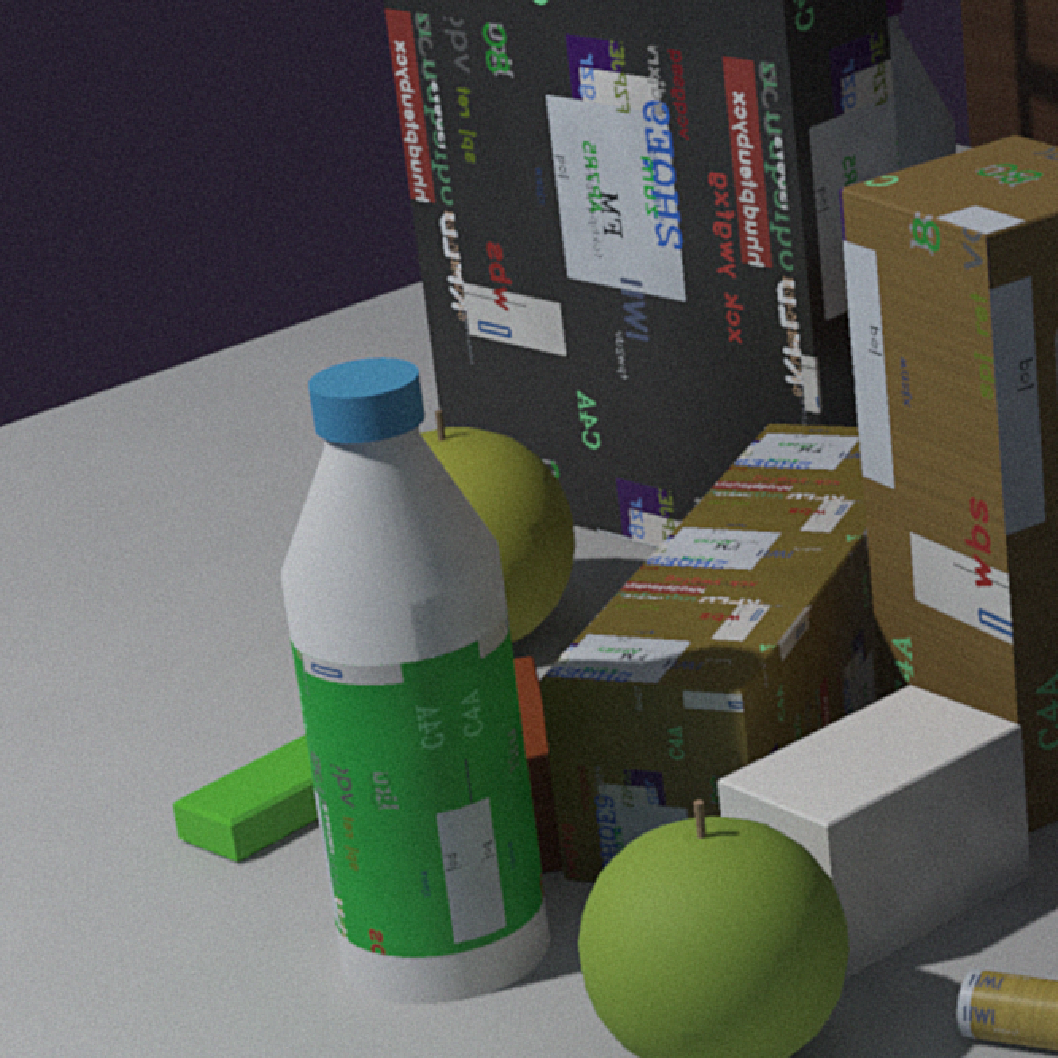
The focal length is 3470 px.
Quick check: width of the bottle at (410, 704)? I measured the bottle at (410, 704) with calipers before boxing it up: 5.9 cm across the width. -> 5.9 cm
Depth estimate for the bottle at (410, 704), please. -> about 93.5 cm
